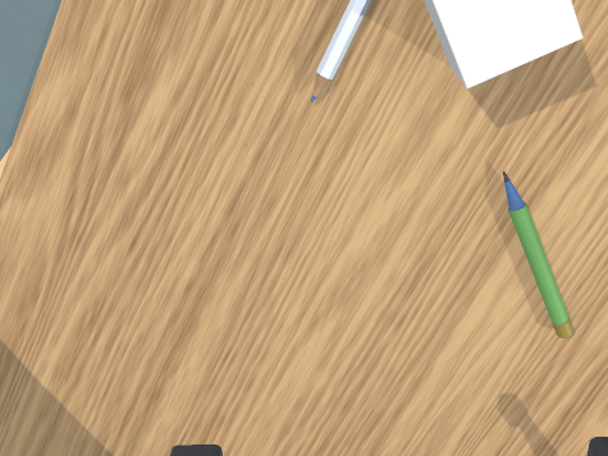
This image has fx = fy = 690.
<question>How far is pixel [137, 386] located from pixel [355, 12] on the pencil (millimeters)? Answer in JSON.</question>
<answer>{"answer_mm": 254}</answer>
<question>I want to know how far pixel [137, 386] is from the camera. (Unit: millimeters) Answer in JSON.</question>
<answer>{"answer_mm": 426}</answer>
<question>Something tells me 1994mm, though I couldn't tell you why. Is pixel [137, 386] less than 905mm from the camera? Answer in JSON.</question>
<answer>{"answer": true}</answer>
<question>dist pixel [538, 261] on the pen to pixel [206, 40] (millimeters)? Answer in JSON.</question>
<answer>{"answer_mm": 208}</answer>
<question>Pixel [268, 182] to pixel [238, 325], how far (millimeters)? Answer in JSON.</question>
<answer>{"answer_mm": 91}</answer>
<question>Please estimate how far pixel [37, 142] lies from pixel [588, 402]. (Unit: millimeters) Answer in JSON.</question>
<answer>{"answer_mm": 349}</answer>
